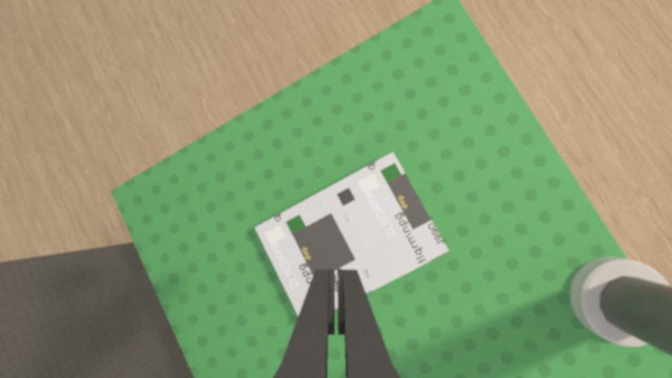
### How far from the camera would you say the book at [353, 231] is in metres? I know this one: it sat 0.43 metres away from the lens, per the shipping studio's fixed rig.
0.43 metres

